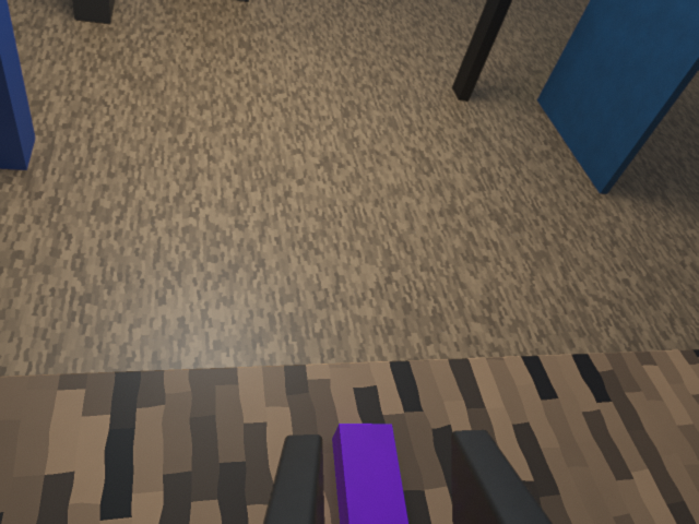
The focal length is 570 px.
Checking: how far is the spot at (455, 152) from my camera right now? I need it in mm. About 2081 mm from the camera.
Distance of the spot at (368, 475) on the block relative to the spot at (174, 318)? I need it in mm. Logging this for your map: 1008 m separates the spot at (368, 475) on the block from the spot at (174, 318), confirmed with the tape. That 1008 m doesn't fit this picture. I'd estimate 1008 mm.
